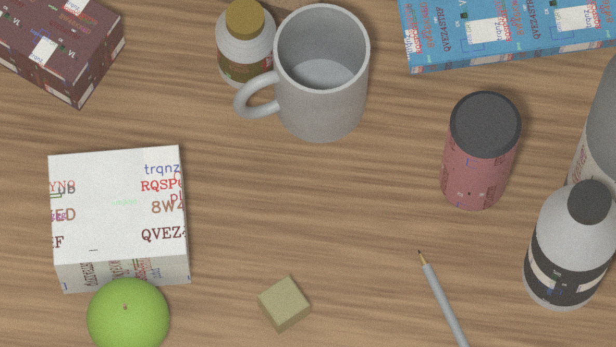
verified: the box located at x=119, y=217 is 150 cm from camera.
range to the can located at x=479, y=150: 147 cm.
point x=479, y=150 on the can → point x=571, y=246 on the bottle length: 9 cm.
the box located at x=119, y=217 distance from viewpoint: 150 cm.
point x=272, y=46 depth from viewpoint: 156 cm.
